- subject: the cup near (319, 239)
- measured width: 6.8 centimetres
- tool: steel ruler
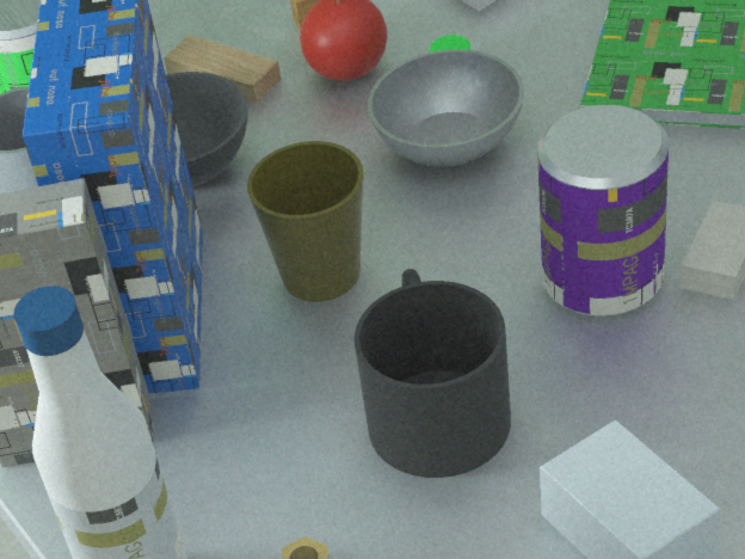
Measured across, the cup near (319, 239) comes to 6.8 centimetres.
